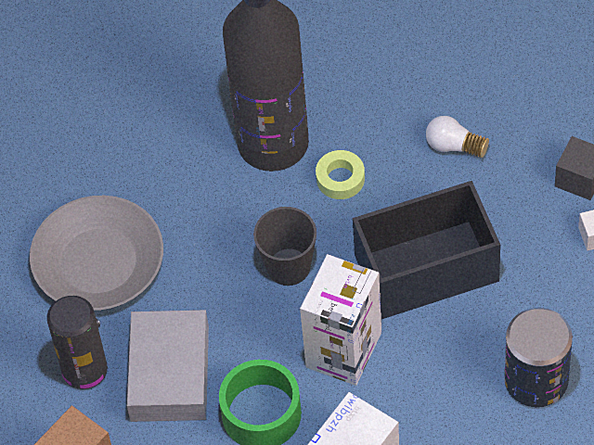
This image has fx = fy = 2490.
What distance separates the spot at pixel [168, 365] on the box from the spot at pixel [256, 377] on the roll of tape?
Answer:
Around 0.1 metres
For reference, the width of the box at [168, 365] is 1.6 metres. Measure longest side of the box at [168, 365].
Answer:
Around 0.13 metres
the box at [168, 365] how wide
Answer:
Roughly 0.09 metres. The 1.6 metres figure must have the wrong number or unit.
